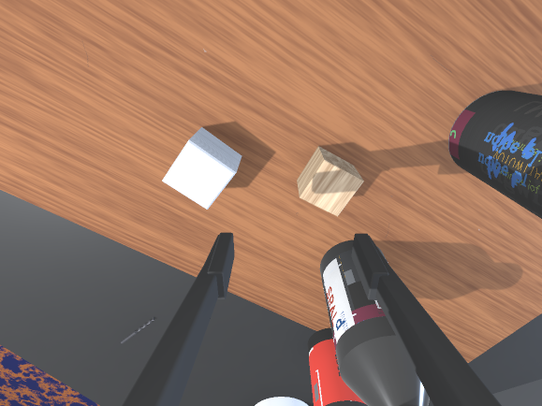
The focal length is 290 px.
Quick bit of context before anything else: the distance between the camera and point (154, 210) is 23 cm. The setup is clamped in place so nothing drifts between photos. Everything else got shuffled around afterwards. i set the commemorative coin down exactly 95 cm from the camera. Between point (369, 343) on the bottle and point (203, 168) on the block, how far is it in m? 0.139
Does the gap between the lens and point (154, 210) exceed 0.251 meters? No.
